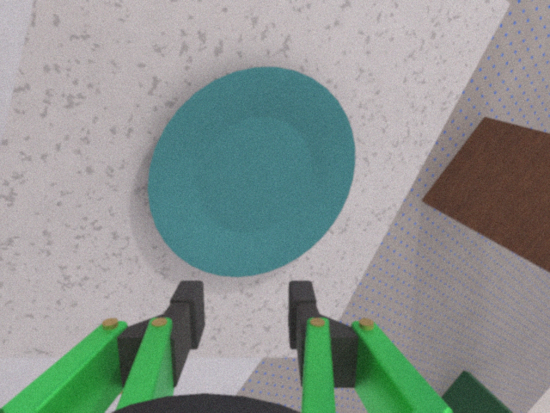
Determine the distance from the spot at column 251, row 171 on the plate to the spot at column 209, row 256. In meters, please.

roughly 0.098 m

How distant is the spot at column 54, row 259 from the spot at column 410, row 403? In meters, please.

Close to 0.339 m.

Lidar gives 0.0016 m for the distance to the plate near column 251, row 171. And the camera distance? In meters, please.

Roughly 0.378 m. The 0.0016 m figure must have the wrong number or unit.

